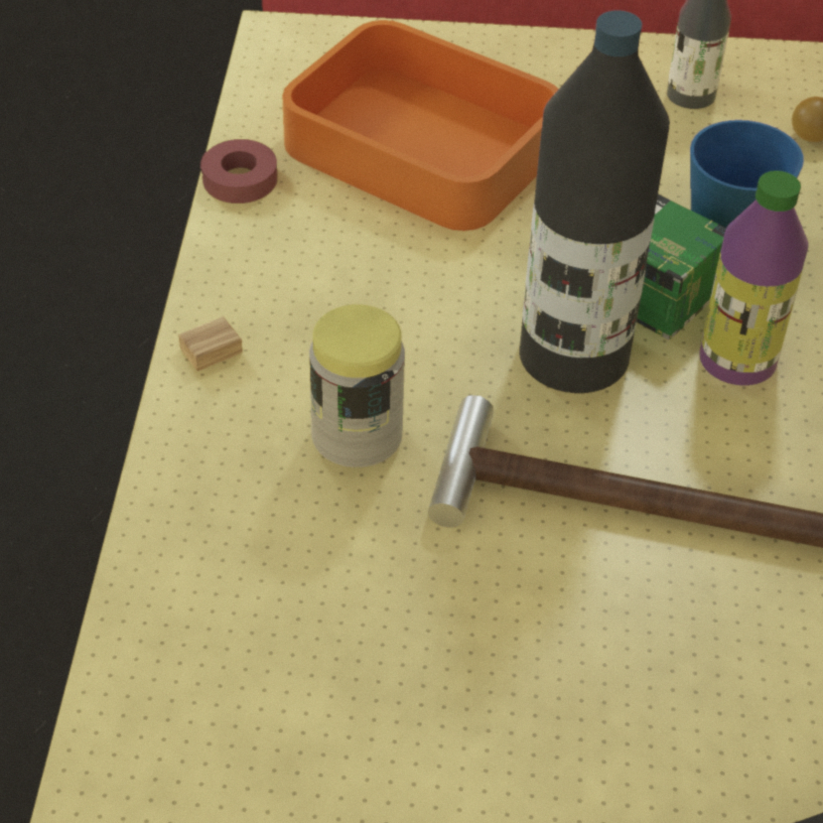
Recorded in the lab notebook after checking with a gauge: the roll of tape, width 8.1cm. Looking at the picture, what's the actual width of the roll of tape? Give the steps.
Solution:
True size = 8.1 cm (as stated)
No estimate is needed, so the answer is 8.1 cm.
